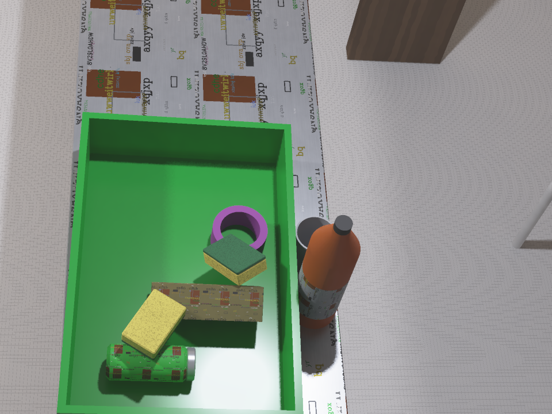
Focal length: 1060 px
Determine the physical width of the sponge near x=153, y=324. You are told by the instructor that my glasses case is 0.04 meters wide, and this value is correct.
0.07 meters

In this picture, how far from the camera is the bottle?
1.78 meters

